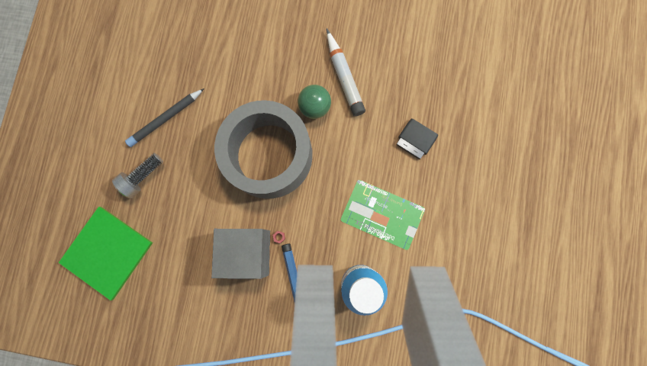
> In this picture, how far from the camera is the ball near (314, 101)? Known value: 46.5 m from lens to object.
46.5 m can't be right. It looks like about 46.5 centimeters.
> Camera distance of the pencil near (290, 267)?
About 46.7 centimeters.
